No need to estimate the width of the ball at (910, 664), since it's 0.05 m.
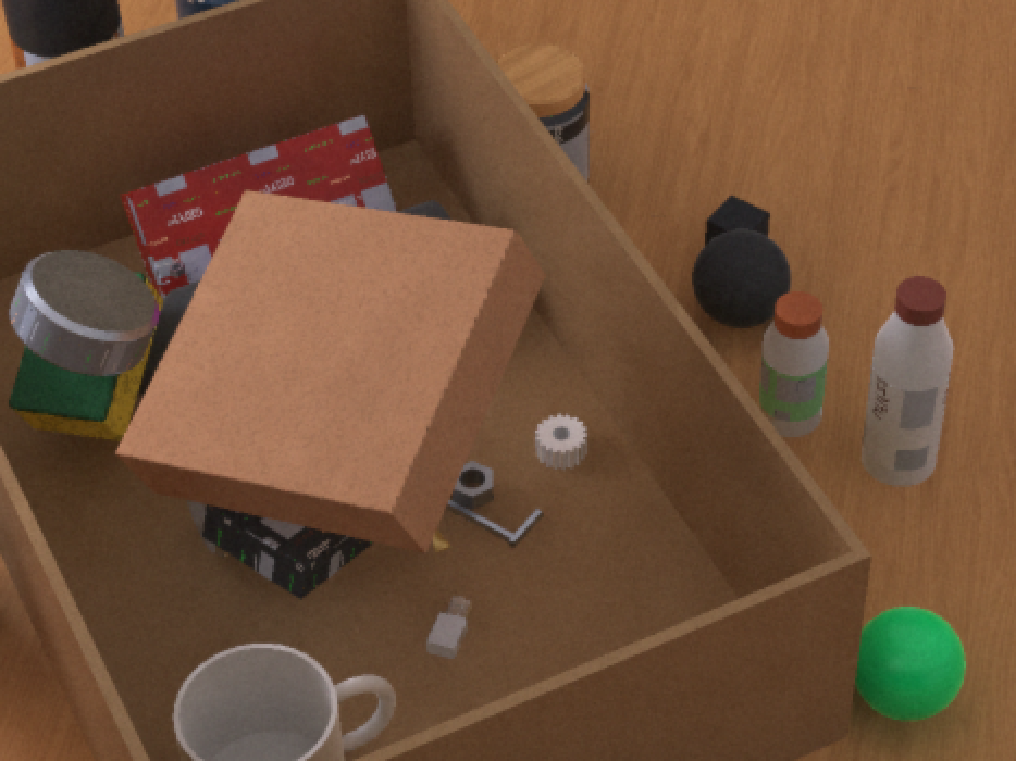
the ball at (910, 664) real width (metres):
0.05
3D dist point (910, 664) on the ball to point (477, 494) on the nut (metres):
0.25
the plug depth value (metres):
1.23
